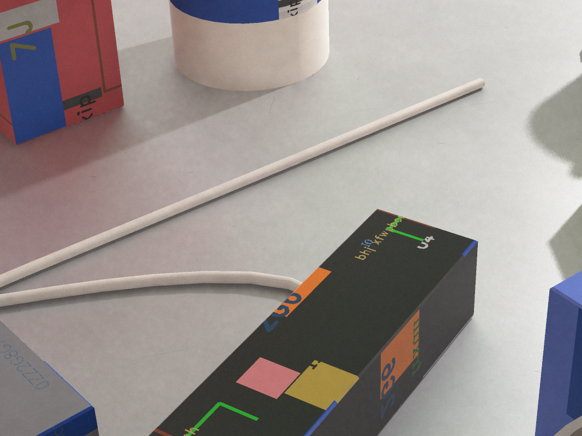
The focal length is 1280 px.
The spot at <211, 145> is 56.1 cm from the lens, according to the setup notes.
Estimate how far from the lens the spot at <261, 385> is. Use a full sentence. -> Along the camera's viewing axis, the spot at <261, 385> is 38.2 cm out.
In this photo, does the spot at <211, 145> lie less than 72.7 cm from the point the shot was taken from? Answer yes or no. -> Yes
